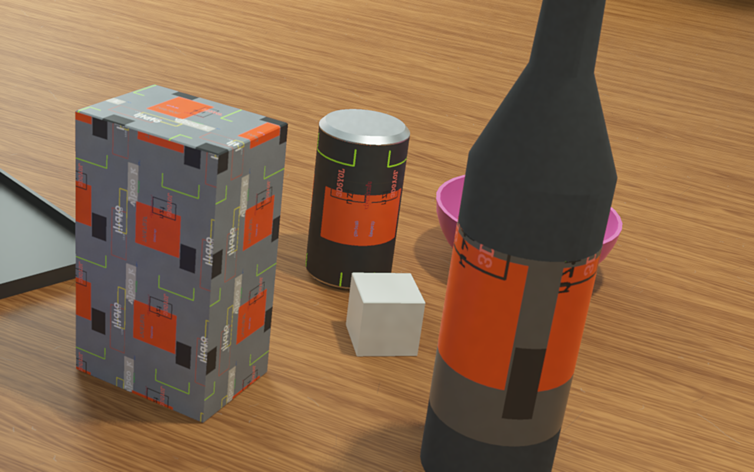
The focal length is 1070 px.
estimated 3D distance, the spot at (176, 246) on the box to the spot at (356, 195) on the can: 7.8 in
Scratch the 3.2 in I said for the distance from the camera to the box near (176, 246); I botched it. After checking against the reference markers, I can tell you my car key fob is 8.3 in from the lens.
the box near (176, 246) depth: 23.1 in
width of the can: 2.5 in
